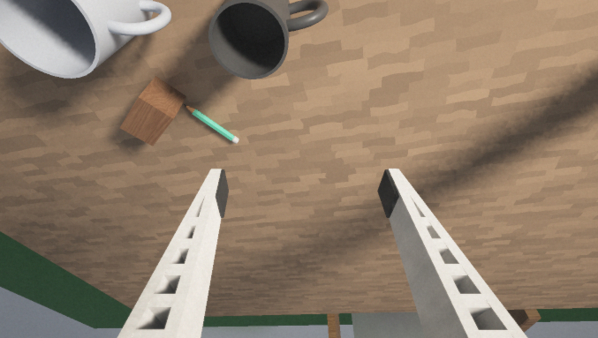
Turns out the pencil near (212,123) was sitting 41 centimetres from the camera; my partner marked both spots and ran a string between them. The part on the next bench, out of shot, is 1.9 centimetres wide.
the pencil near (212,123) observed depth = 41 centimetres.
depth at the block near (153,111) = 34 centimetres.
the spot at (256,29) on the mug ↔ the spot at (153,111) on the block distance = 17 centimetres.
